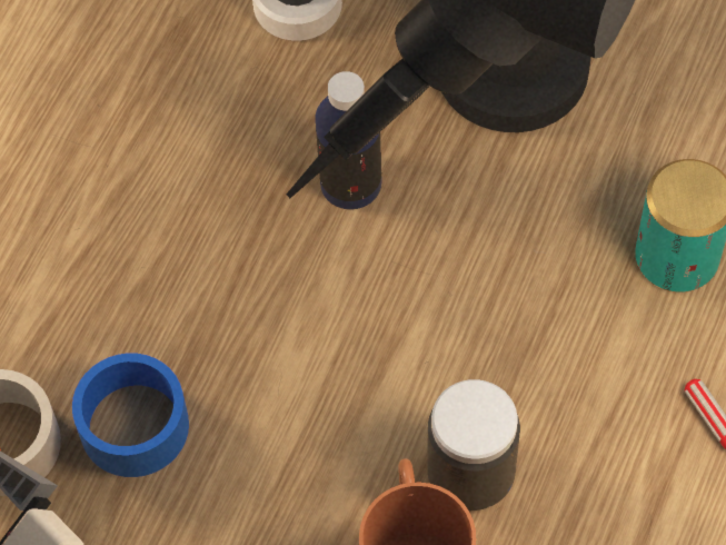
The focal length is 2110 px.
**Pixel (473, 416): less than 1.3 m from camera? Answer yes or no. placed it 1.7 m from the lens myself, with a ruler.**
No

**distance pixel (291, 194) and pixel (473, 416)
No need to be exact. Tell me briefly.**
It comes to 0.3 m.

